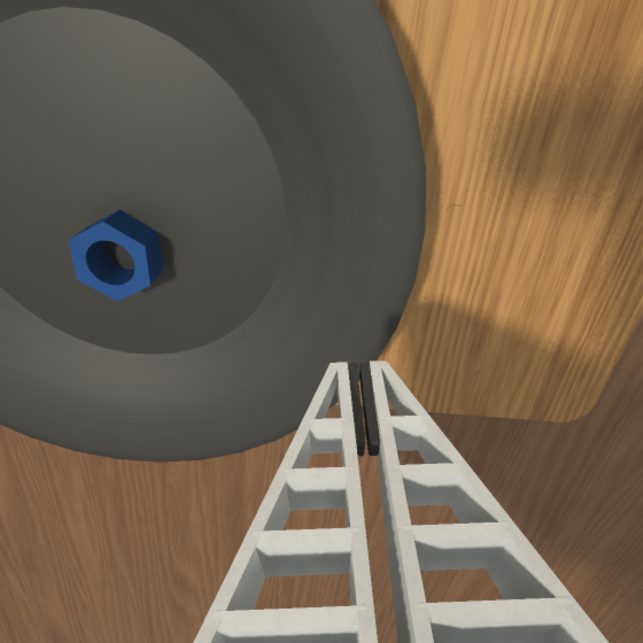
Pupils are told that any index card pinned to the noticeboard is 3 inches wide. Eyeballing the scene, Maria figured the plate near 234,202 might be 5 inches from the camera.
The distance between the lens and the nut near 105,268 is 6 inches.
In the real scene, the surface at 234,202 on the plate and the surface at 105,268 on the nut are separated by 2 inches, point to point.
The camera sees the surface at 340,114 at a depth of 5 inches.
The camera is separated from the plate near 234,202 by 6 inches.
